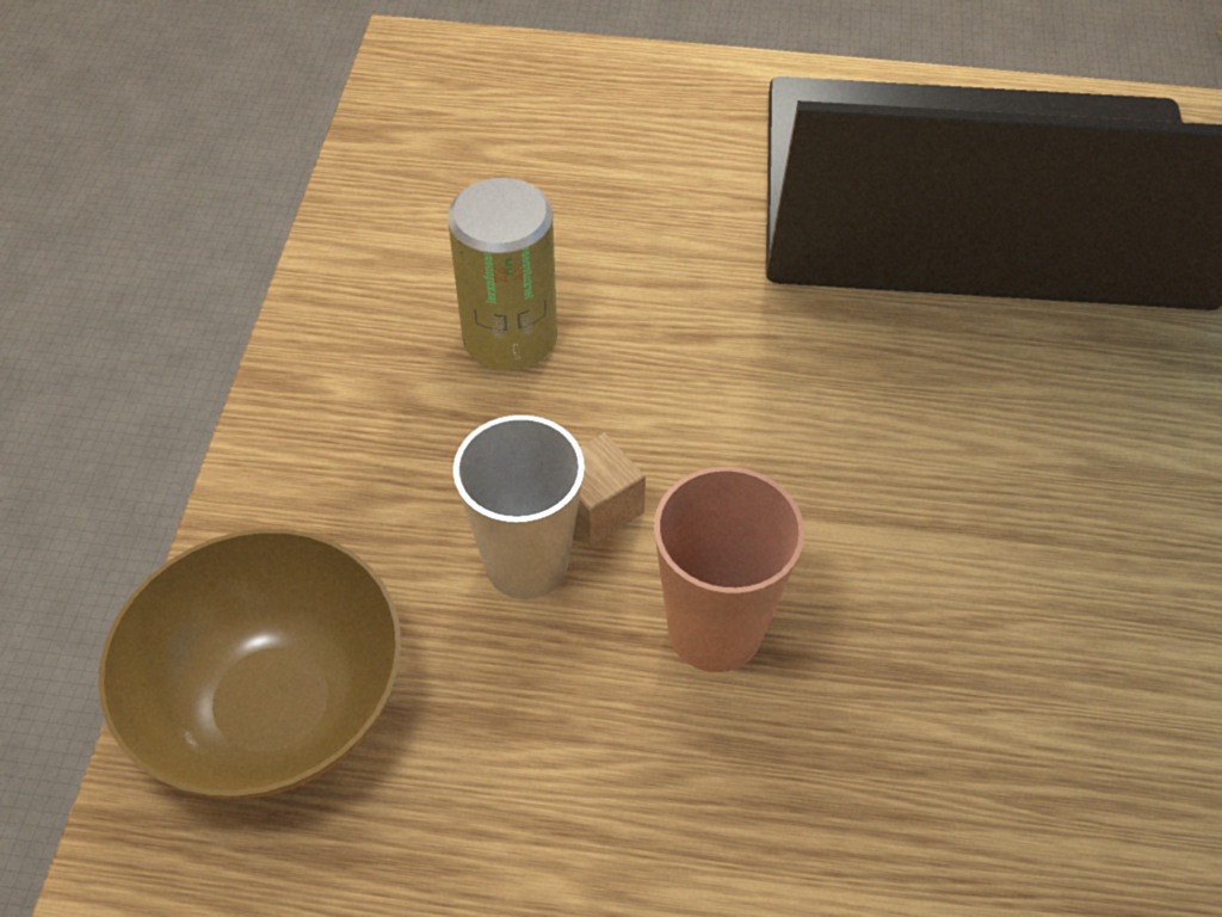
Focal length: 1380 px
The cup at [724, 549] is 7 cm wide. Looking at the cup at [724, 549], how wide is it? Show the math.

Actual size = 7.0 cm (from the question)
No estimate is needed, so the answer is 7.0 cm.
